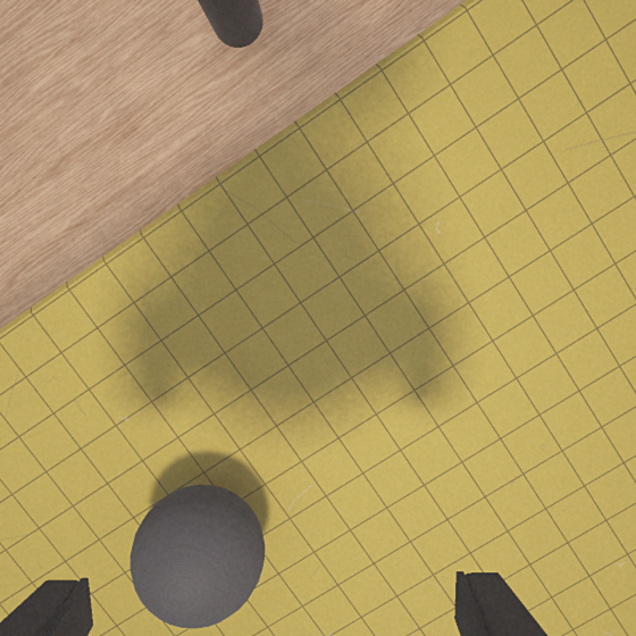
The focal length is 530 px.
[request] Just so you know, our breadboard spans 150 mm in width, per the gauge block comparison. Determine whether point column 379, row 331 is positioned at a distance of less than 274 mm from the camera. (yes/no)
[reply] yes
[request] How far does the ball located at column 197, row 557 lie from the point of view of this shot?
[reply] about 154 mm
